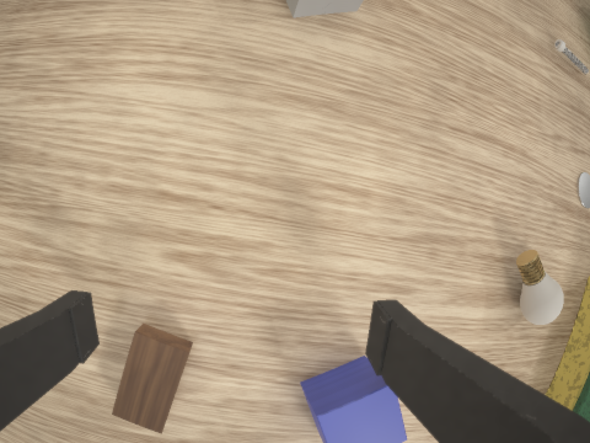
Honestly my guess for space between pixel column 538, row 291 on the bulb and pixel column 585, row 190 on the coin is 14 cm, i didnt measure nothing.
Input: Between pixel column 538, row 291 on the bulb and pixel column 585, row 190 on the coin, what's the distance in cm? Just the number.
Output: 10.4
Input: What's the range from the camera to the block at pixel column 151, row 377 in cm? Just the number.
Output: 11.6
